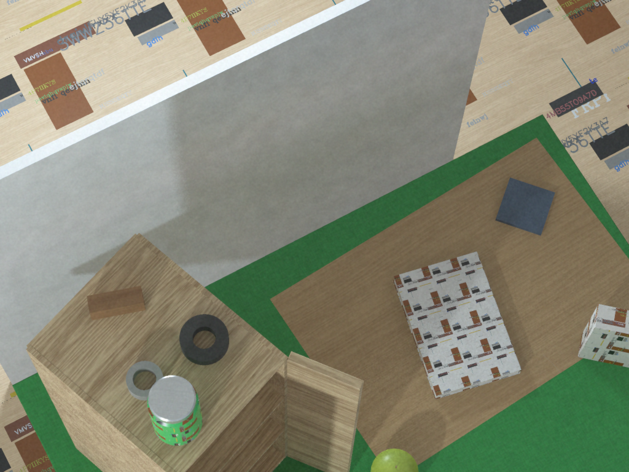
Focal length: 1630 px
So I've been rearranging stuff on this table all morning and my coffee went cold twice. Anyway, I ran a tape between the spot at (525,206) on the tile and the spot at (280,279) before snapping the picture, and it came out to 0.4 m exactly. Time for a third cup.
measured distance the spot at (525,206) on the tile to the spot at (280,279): 0.4 m.
